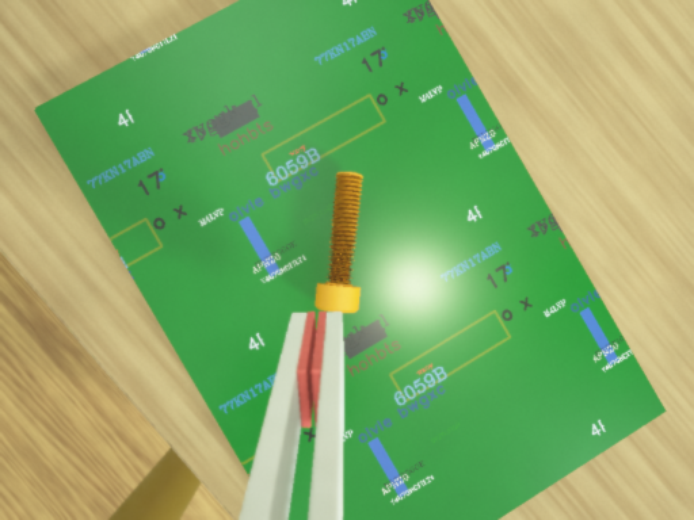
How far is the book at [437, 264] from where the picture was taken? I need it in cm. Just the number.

15

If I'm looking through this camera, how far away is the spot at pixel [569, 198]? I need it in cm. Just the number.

17

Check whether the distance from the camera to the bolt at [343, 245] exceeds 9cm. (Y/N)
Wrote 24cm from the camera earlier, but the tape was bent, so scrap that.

Y

